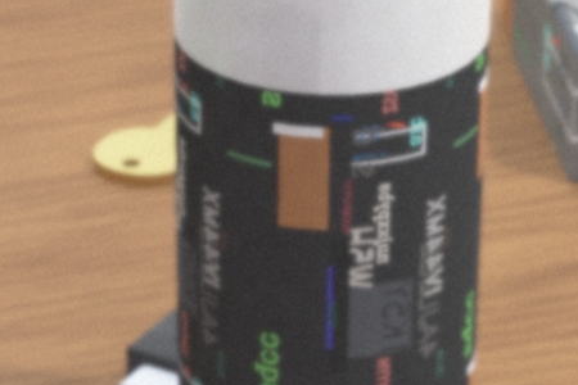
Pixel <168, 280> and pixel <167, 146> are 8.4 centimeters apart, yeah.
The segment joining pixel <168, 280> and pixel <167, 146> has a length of 8.4 centimeters.
